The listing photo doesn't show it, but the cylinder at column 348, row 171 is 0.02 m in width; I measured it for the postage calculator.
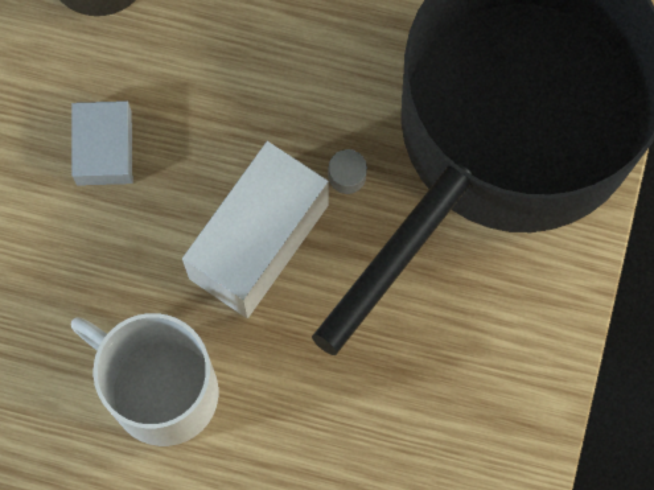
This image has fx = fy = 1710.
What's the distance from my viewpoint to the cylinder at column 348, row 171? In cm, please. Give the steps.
Actual span ≈ 2.0 cm (from the question)
Edges: (329, 171), (366, 171)
Span in the image = 366 - 329 = 37 px
Depth = focal length · actual span / span in the image = 1710 · 2.0 / 37 = 92.4 cm
